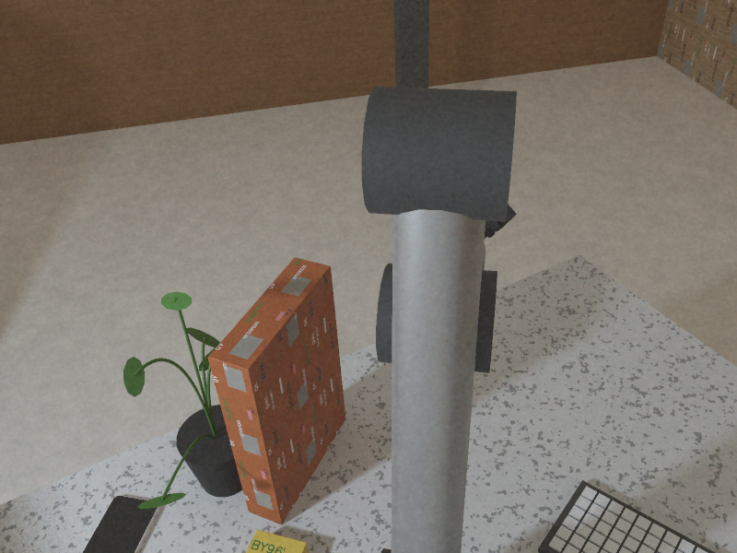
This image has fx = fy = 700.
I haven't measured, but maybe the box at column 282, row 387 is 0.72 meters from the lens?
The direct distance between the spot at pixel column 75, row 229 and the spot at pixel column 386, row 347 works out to 2.58 meters.
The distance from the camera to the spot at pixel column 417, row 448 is 0.6 meters.
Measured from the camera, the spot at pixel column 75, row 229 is 2.87 meters away.
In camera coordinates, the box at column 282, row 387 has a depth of 0.86 meters.
